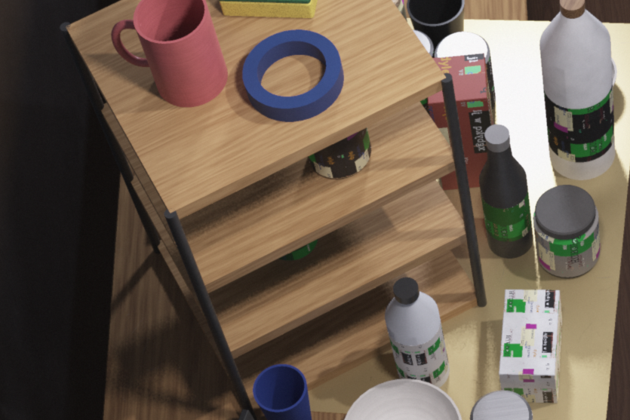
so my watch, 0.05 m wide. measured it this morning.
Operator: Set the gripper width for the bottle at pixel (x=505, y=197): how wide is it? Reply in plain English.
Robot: For the bottle at pixel (x=505, y=197), the width is 0.06 m.
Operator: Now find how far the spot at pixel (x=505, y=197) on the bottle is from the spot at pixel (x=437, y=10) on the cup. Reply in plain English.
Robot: The segment joining the spot at pixel (x=437, y=10) on the cup and the spot at pixel (x=505, y=197) on the bottle has a length of 0.39 m.
